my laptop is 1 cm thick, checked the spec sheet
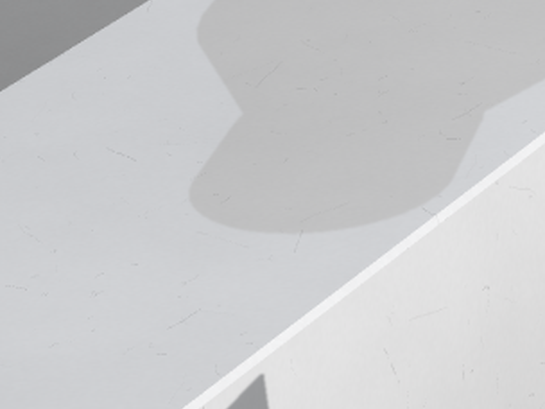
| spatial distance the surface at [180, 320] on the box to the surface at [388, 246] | 2.9 cm |
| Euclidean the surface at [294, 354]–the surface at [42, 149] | 7.2 cm |
